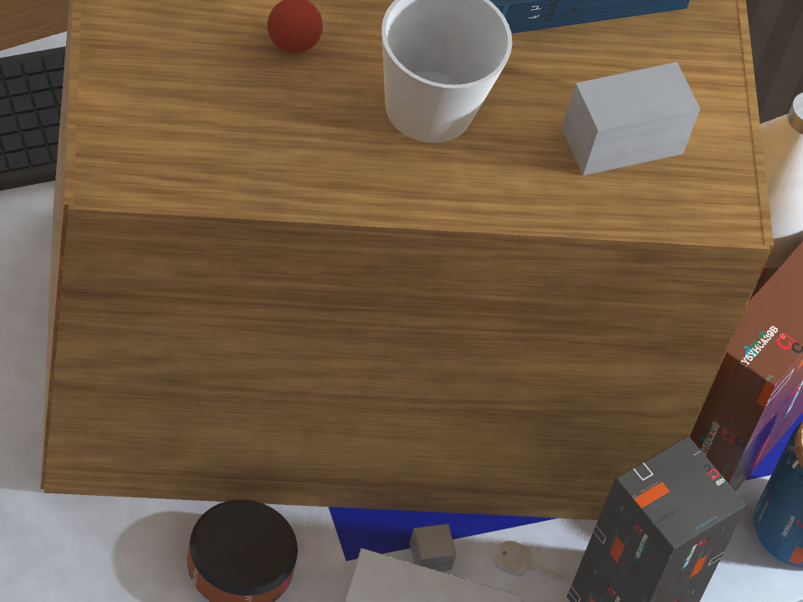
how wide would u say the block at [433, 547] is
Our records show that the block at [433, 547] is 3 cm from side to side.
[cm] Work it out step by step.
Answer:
Actual size: about 3.0 cm (your figure)
Answer: 3.0 cm
